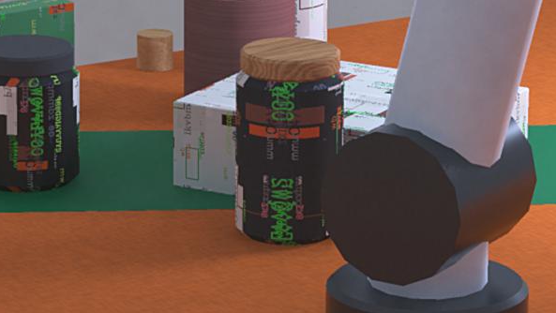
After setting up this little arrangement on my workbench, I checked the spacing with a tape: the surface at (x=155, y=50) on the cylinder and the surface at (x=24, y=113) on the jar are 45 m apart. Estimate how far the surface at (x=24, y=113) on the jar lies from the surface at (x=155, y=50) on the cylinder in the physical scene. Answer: 45 m can't be right. It looks like about 0.36 m.
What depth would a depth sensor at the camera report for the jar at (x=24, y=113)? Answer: Approximately 2.31 m
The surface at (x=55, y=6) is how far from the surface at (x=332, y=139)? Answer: Approximately 0.36 m
